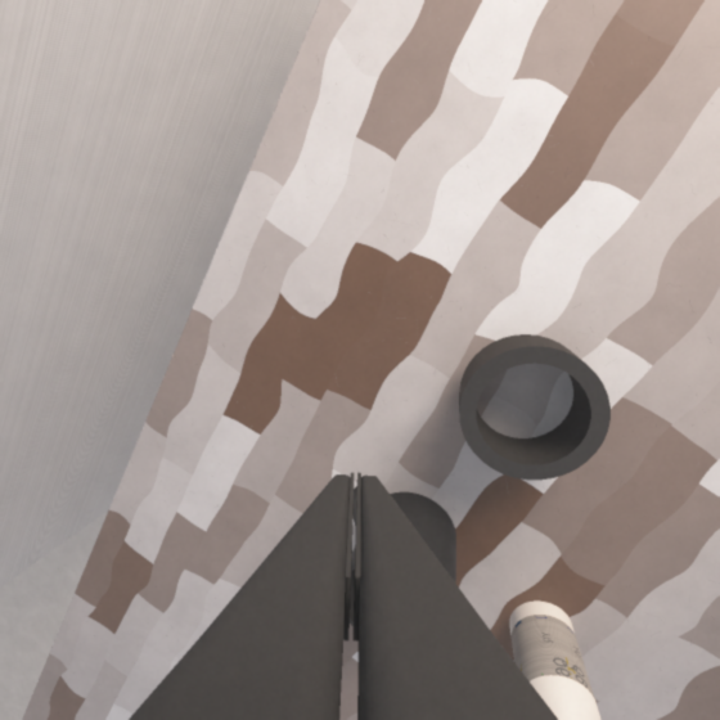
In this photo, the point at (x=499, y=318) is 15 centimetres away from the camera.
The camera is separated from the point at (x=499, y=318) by 15 centimetres.
